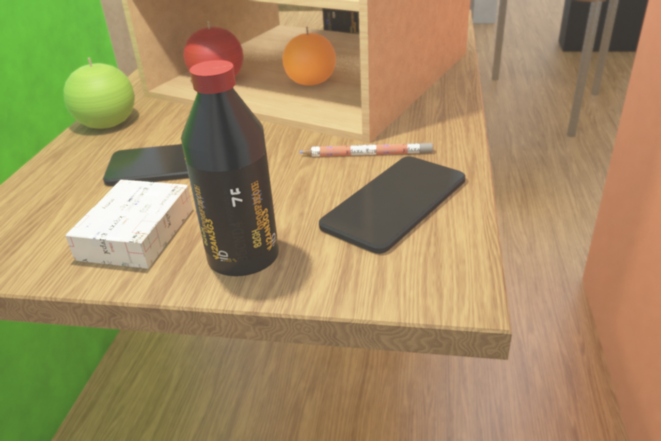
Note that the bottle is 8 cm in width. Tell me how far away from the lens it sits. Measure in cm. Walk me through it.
True size = 8.0 cm (from the question)
Edge pixels: (188, 176), (267, 160)
Size in the image = sqrt((267 - 188)**2 + (176 - 160)**2) = 81 px
Focal length ~ 600 px
Depth = focal length * true size / size in the image = 600 * 8.0 / 81 = 59.3 cm
